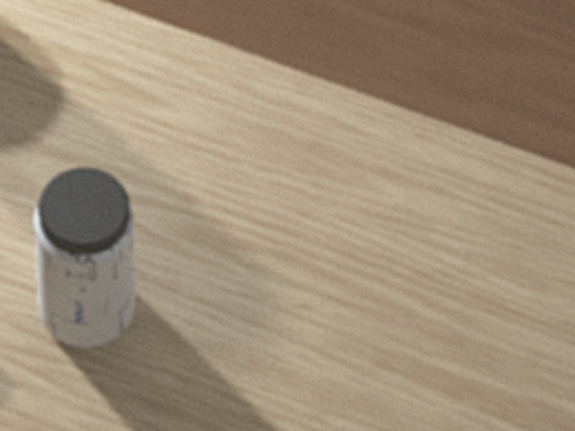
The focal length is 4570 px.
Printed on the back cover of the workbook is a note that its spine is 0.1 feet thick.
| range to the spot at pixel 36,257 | 9.6 feet |
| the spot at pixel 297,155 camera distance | 10 feet |
